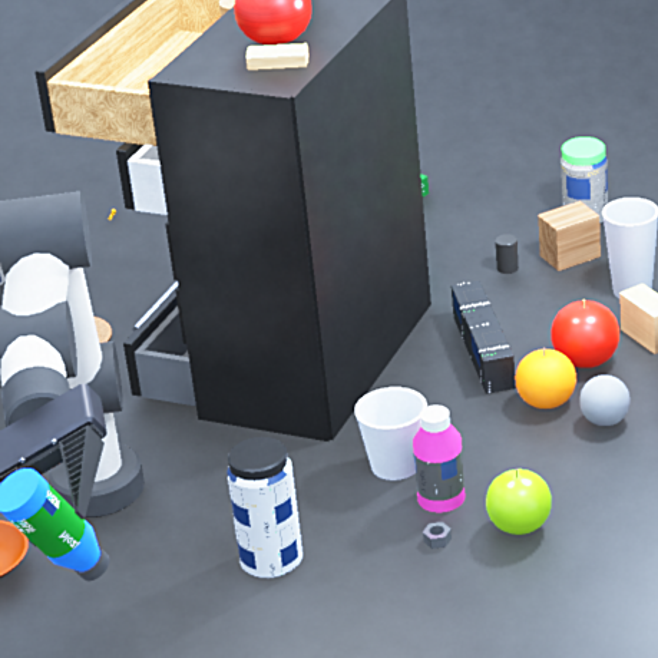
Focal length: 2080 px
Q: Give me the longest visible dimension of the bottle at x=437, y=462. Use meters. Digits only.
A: 0.12
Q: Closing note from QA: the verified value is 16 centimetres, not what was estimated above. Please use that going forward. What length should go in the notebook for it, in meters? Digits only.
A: 0.16
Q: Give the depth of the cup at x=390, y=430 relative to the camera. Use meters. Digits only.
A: 3.05
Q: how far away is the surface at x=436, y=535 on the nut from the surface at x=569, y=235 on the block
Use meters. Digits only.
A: 0.79
